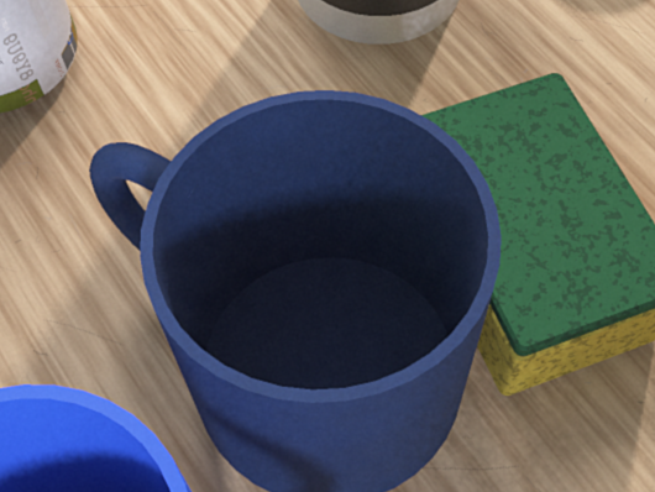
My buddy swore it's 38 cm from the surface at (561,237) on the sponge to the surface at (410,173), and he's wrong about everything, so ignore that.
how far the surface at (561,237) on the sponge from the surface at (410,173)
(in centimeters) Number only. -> 5.4
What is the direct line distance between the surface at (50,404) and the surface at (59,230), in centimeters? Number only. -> 14.5
